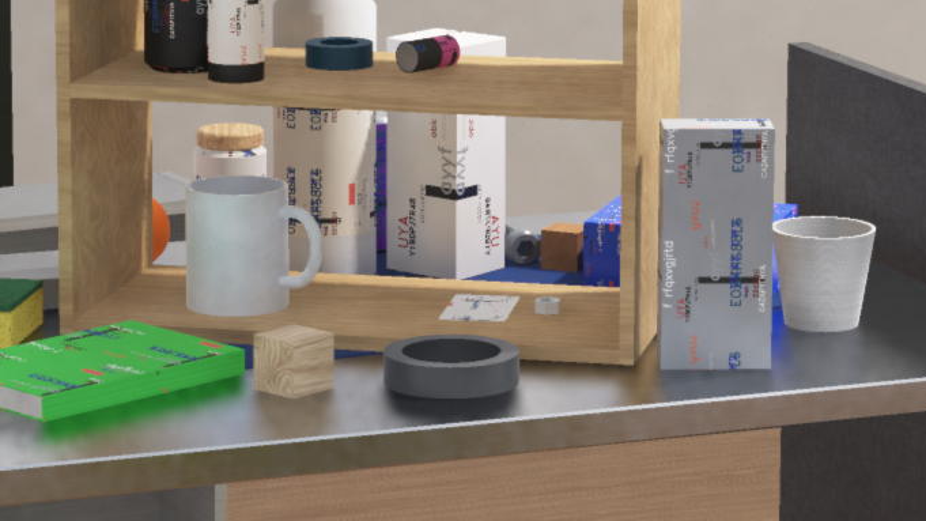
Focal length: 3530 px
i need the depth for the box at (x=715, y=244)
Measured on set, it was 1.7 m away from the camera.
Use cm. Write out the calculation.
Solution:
Depth ≈ 170.0 cm (as stated)
There's nothing to calculate: the depth is 170.0 cm.
